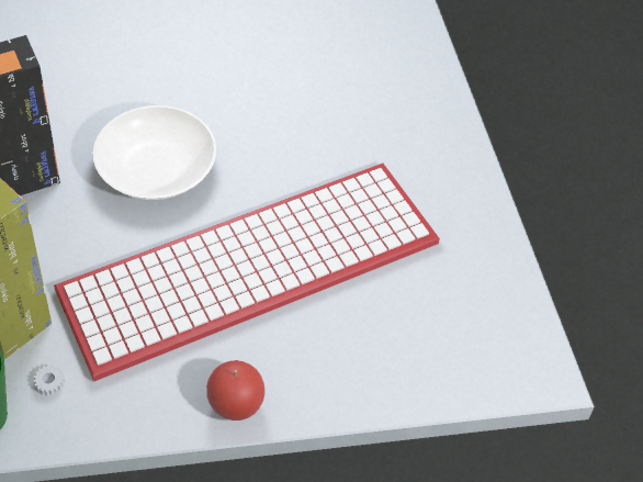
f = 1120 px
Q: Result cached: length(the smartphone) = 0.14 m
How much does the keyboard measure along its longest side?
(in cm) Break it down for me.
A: Depth ≈ 129.6 cm
Endpoints: (74, 333), (409, 199)
Span in the image = √((409 − 74)² + (333 − 199)²) = 361 px
Real span = depth × span in the image / focal length = 129.6 × 361 / 1120 = 41.8 cm
